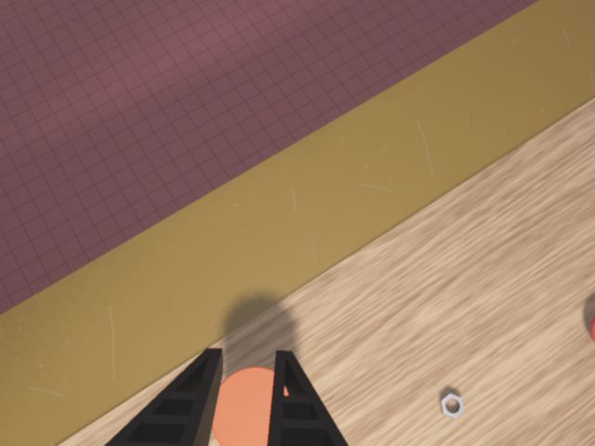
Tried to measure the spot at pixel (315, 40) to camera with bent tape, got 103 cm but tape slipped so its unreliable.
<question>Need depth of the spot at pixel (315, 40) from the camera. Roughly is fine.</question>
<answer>131 cm</answer>
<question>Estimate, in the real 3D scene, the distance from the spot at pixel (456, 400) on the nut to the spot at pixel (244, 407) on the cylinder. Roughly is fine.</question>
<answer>14 cm</answer>
